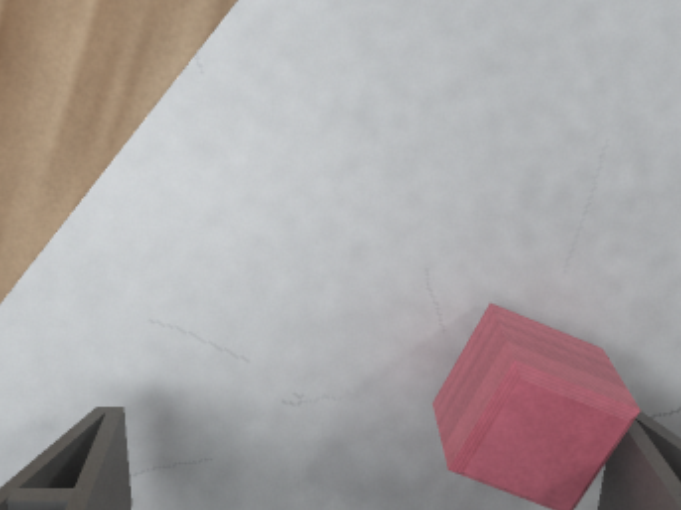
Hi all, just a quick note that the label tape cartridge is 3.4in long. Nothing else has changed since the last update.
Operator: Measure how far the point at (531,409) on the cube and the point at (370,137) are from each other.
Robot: Looks like 1.6in.
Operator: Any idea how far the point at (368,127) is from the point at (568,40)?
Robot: I get 1.1in.
